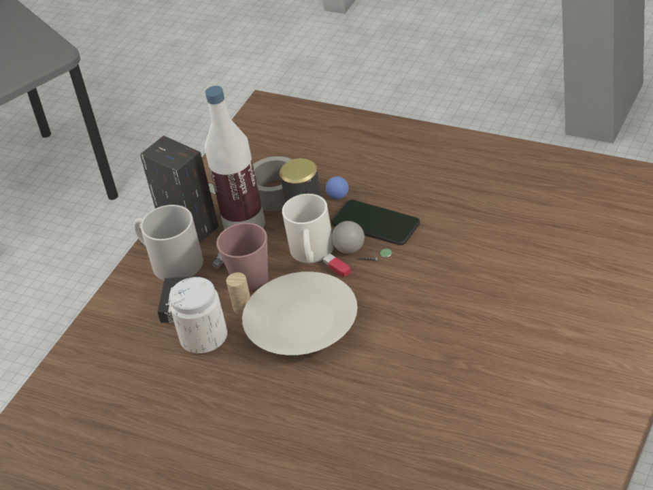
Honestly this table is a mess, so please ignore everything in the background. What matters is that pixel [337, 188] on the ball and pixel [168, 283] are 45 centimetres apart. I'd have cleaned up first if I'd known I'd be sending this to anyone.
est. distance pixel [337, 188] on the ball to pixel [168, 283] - 45 centimetres.
